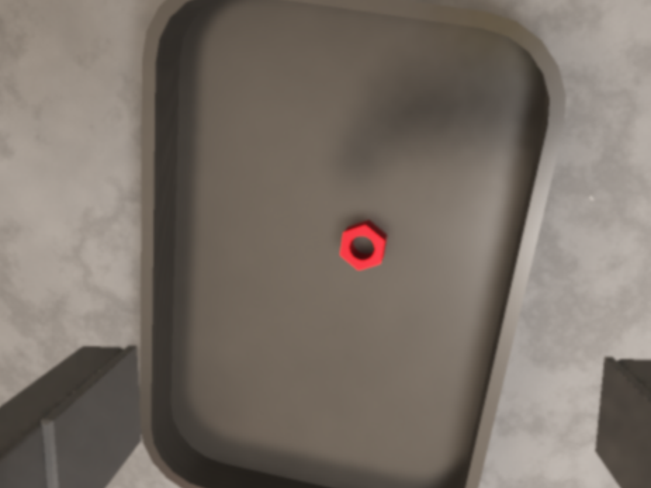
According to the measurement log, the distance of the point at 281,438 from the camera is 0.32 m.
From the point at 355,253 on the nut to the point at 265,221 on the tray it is 0.042 m.
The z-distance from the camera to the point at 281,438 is 0.32 m.
